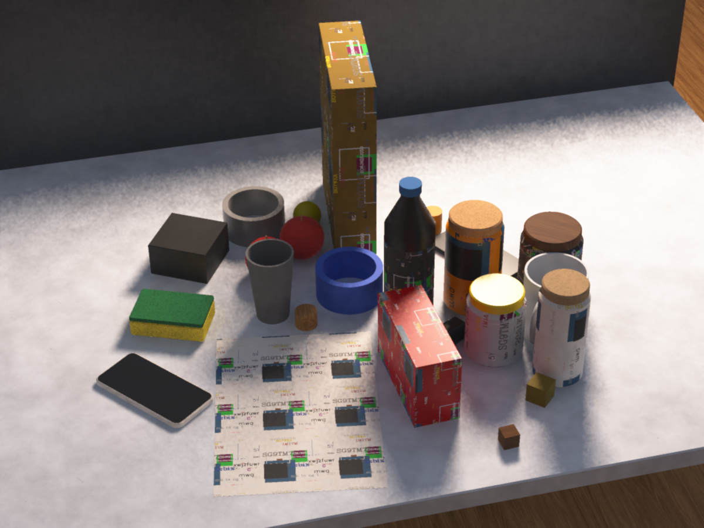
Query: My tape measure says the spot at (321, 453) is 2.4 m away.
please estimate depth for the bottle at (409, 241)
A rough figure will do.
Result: 2.5 m.
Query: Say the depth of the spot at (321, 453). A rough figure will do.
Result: 2.4 m.
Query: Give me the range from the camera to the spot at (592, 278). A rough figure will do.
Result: 2.8 m.
